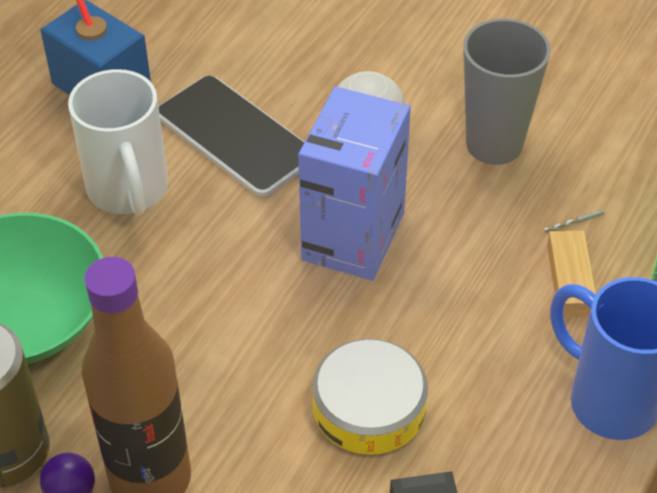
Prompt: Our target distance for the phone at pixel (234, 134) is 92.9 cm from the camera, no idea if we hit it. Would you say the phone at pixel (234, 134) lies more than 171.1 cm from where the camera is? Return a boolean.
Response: False

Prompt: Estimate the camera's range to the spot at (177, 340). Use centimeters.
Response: 106.8 cm.

